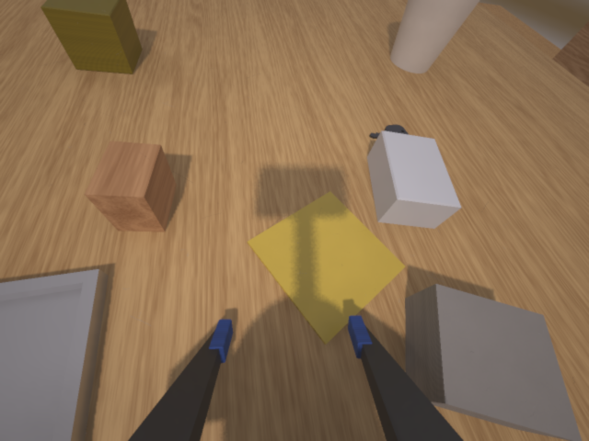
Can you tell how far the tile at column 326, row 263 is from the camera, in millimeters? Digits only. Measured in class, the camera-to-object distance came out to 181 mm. 181
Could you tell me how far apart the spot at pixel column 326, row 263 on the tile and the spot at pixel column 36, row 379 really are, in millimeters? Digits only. 170
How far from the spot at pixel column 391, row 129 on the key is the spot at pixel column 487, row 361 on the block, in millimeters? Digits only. 232
